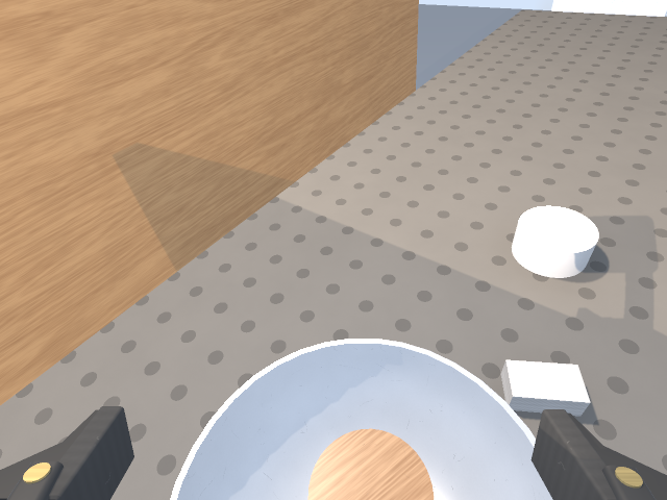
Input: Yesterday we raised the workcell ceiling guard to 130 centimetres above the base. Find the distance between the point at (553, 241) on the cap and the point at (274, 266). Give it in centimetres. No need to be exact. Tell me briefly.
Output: Somewhere around 23 centimetres.
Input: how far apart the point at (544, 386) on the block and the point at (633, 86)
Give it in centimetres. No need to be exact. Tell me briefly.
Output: About 51 centimetres apart.
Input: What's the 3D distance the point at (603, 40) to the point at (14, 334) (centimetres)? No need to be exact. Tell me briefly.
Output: approx 100 centimetres
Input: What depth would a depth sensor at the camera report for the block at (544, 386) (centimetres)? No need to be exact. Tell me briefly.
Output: I'd say 23 centimetres.
